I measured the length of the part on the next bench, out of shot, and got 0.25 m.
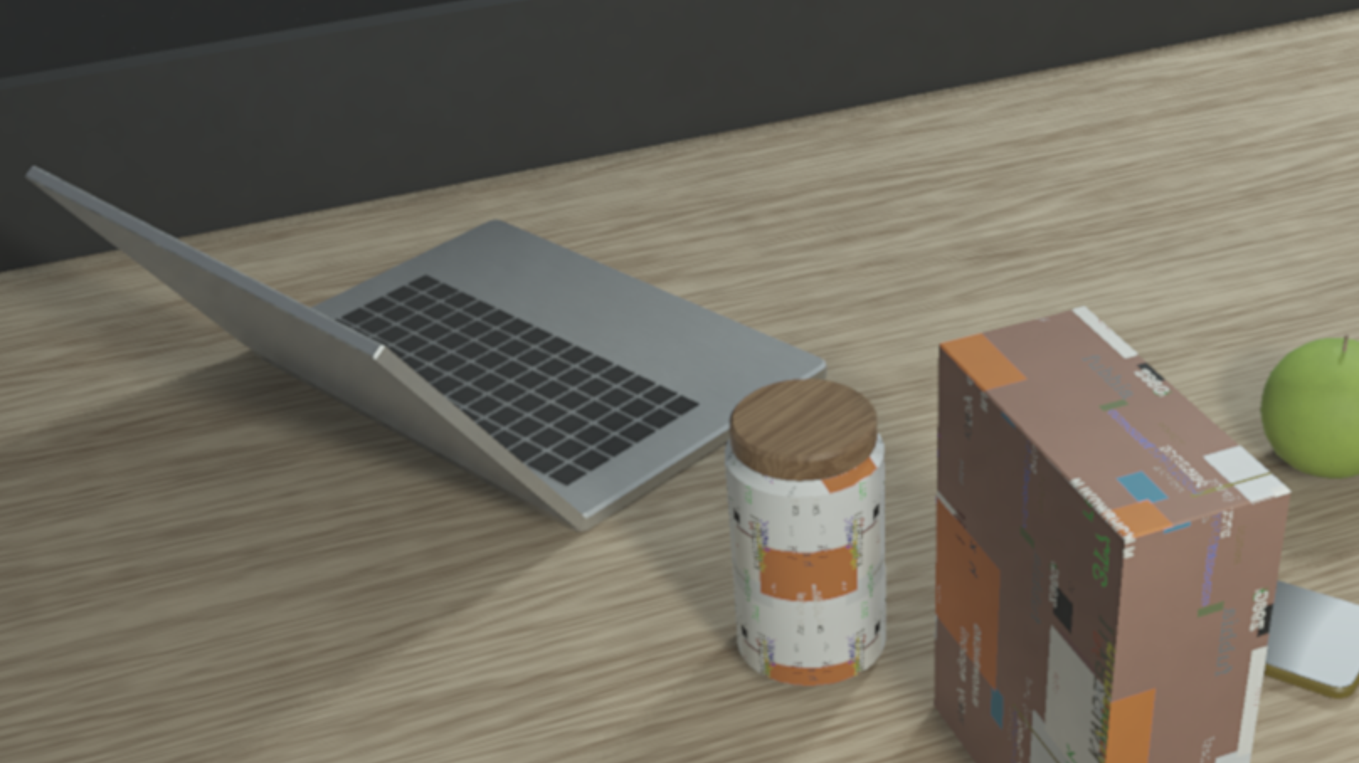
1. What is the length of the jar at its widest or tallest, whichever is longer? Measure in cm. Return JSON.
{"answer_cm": 15.4}
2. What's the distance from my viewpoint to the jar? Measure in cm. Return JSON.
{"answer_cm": 89.6}
